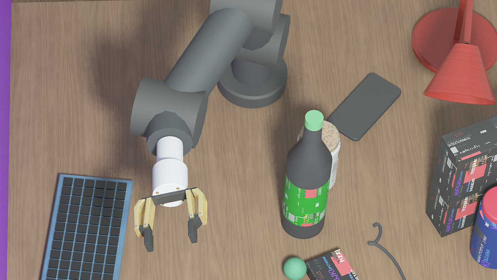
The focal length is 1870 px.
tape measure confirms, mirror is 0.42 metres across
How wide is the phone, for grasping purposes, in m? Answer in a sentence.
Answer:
The span of the phone from edge to edge is 0.07 metres.
